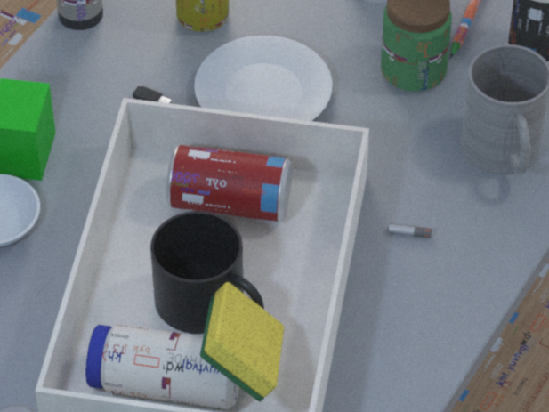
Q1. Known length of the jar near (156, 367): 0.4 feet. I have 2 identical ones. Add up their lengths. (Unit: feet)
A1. 0.8 feet.

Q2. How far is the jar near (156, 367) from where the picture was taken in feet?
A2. ~5.9 feet.

